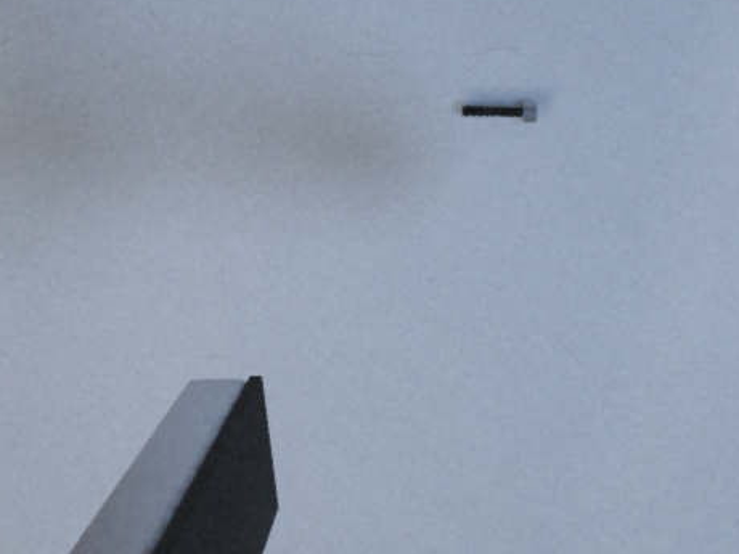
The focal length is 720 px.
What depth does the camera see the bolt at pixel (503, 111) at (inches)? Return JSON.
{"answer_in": 8.3}

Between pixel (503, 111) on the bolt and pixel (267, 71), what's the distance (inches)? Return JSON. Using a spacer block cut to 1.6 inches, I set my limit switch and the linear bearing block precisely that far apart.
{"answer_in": 2.8}

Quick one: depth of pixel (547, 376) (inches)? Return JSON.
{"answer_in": 10.4}

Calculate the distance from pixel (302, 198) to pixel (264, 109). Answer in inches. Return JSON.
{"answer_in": 1.2}

